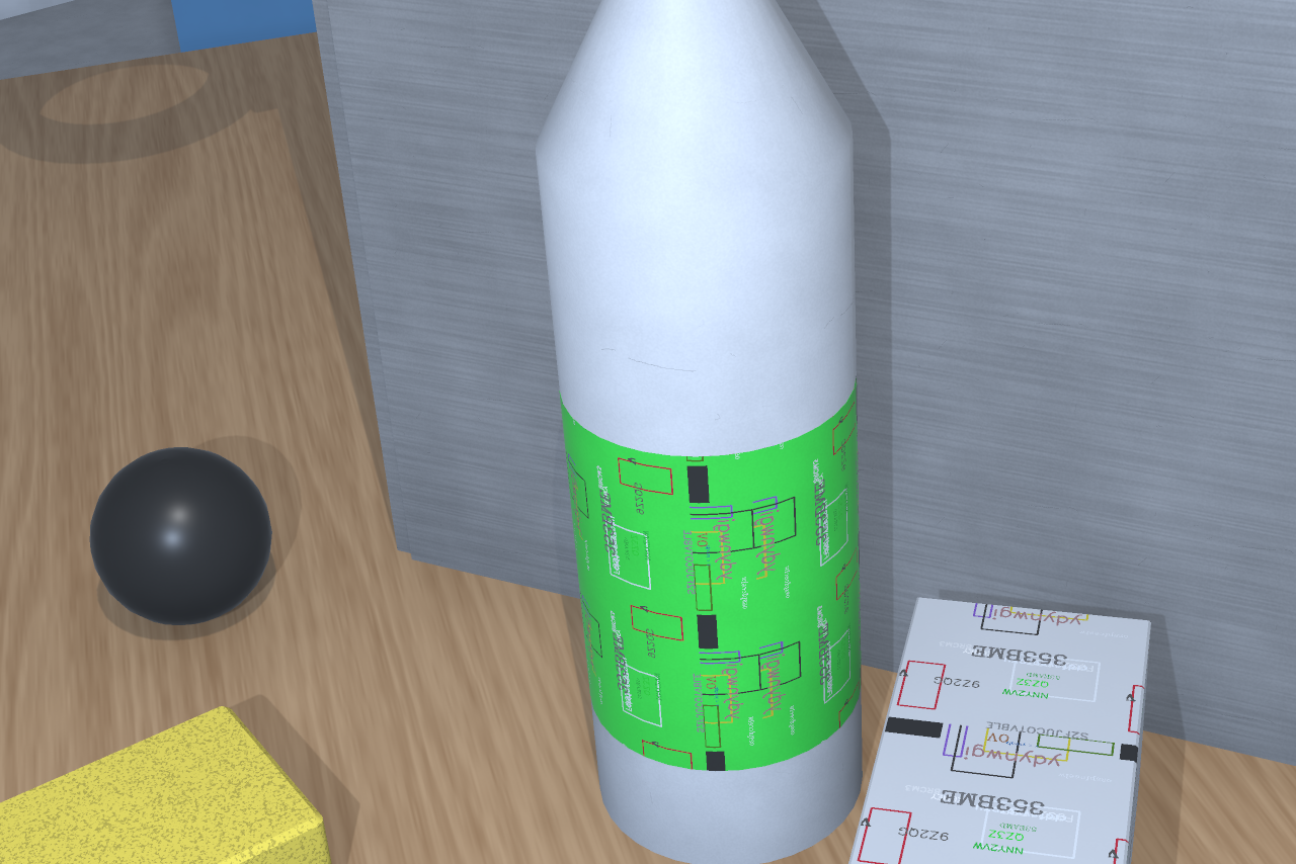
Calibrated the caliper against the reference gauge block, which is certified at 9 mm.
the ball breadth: 65 mm
